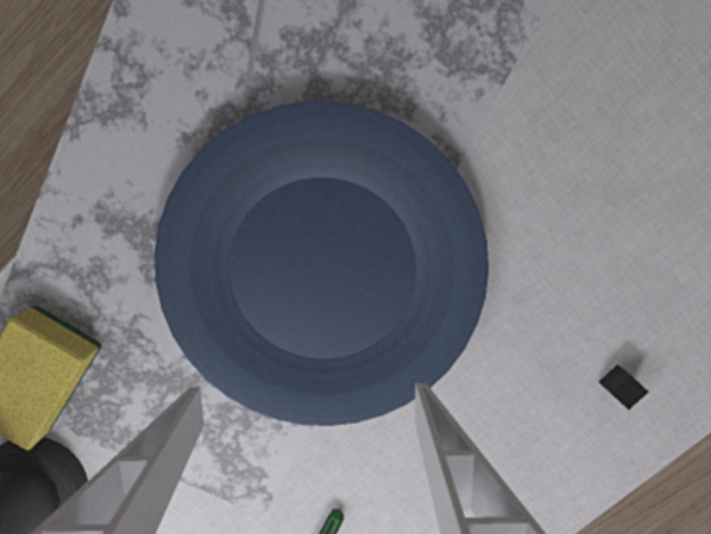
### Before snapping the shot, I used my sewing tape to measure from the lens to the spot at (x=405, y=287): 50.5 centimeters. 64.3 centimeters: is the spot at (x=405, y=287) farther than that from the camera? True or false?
False.

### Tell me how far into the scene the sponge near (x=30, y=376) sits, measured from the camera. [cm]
Depth: 48.4 centimeters.

